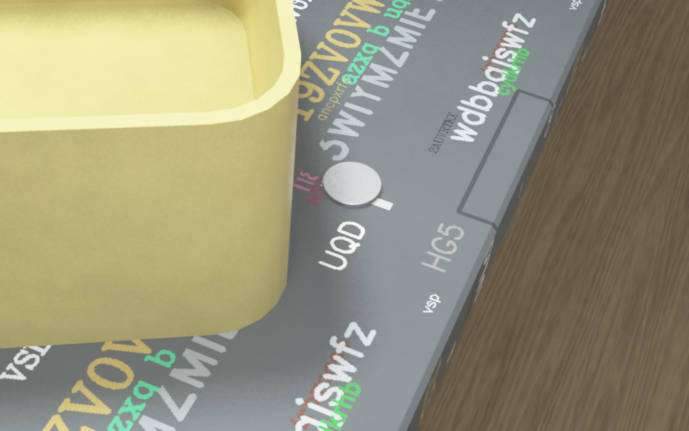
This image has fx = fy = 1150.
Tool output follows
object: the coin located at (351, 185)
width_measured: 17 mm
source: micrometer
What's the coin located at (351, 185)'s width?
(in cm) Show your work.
True span = 1.7 cm, as given
Answer: 1.7 cm
